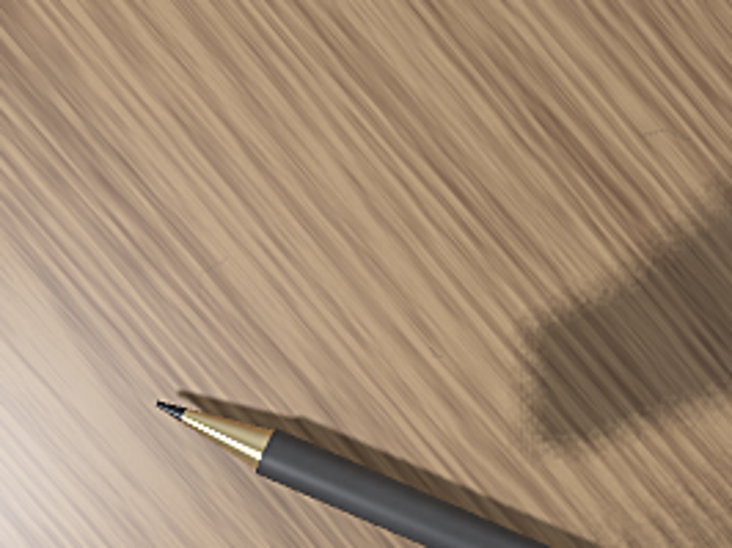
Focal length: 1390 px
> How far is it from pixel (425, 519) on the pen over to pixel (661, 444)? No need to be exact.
Around 4 centimetres, point to point.
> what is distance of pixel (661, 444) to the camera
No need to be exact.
Around 24 centimetres.
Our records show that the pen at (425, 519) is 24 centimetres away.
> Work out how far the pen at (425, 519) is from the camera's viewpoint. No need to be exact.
The camera is 24 centimetres from the pen at (425, 519).
